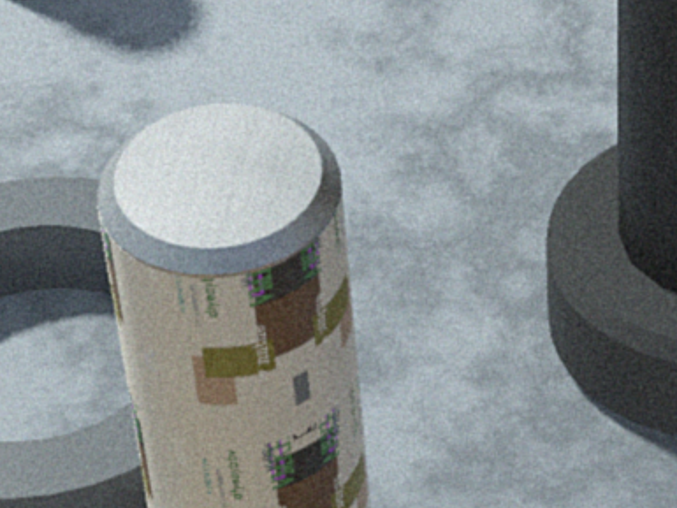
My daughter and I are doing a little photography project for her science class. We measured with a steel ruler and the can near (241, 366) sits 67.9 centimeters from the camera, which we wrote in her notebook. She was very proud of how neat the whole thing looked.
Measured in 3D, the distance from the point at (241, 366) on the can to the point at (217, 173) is 4.2 centimeters.
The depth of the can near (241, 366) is 67.9 centimeters.
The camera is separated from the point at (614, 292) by 77.9 centimeters.
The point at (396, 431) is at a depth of 79.8 centimeters.
